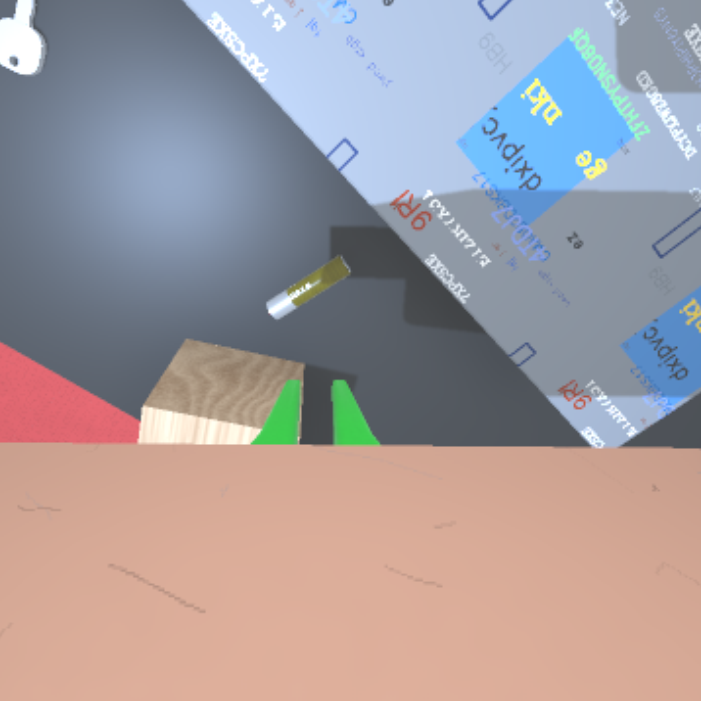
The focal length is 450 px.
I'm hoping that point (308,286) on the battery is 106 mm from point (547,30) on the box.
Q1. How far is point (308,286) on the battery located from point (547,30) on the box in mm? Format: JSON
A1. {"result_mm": 133}

